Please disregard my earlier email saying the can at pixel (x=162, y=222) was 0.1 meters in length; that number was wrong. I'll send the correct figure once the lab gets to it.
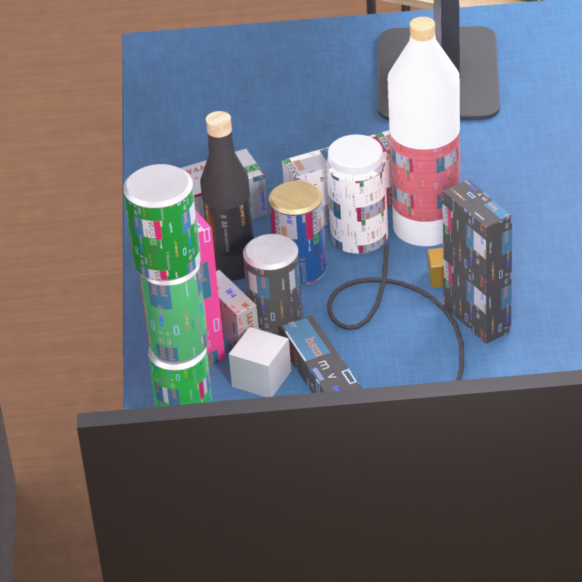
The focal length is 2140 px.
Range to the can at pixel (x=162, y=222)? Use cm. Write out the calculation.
Real size ≈ 12.7 cm
Endpoints: (155, 165), (170, 281)
Size in the image = sqrt((170 - 155)^2 + (281 - 165)^2) = 117 px
Distance = focal length * real size / size in the image = 2140 * 12.7 / 117 = 232.3 cm
